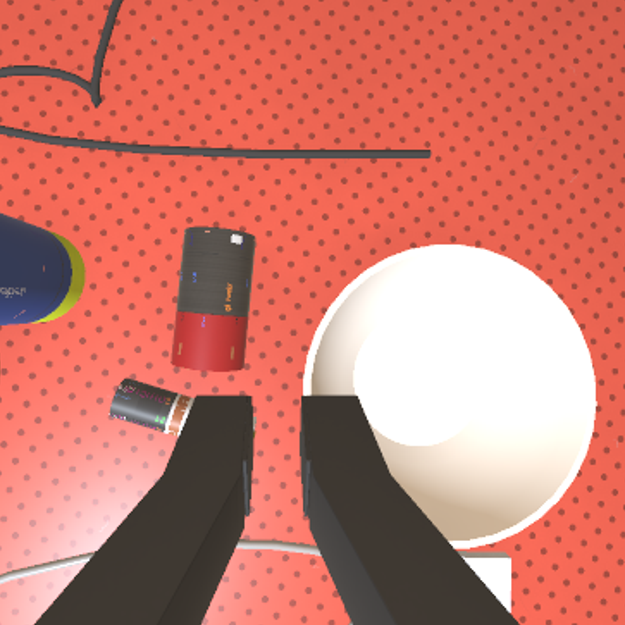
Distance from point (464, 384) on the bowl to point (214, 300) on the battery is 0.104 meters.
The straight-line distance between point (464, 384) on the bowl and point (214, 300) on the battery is 0.104 meters.
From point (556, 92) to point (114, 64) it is 0.185 meters.
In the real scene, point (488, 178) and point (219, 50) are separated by 0.123 meters, point to point.
